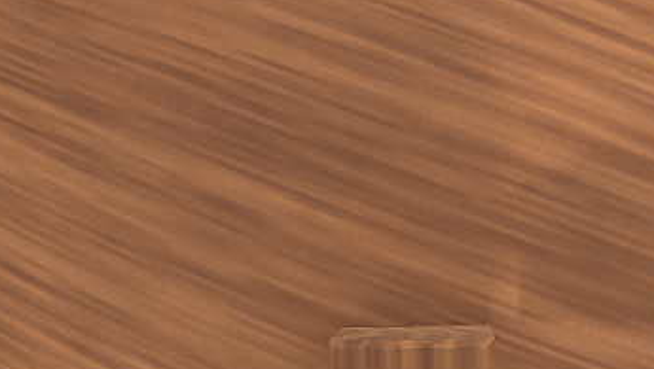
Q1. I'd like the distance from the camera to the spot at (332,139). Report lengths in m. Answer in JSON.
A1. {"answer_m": 0.159}

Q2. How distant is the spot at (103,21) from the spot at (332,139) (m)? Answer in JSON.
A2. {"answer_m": 0.06}

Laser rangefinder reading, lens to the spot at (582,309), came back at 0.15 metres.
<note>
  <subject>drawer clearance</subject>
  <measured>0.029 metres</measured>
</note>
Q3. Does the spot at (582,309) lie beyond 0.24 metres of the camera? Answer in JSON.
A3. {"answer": false}

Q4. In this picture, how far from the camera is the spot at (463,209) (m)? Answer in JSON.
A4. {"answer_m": 0.155}

